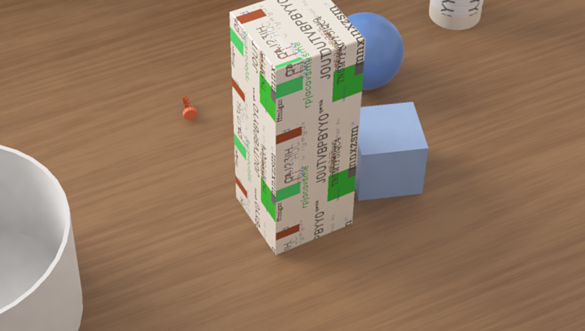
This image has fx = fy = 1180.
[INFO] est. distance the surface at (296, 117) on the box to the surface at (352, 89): 0.05 metres
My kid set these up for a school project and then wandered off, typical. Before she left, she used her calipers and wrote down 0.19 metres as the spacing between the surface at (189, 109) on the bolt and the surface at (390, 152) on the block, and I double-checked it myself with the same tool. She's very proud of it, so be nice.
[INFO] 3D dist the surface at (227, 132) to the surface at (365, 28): 0.15 metres
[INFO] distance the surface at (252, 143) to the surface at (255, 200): 0.06 metres
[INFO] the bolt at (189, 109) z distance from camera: 1 metre
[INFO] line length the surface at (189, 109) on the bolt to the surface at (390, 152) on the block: 0.19 metres
